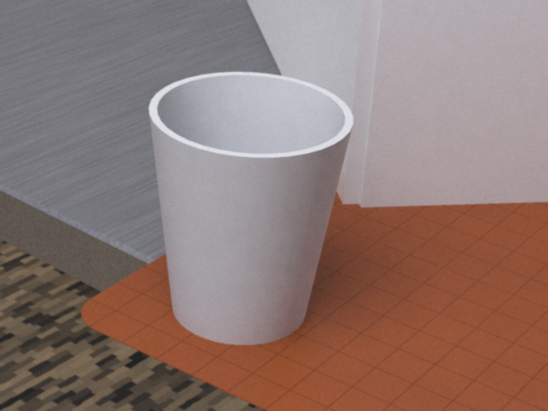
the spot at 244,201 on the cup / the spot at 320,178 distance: 1.2 inches
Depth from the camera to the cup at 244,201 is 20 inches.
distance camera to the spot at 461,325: 22.4 inches
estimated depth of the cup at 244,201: 20 inches
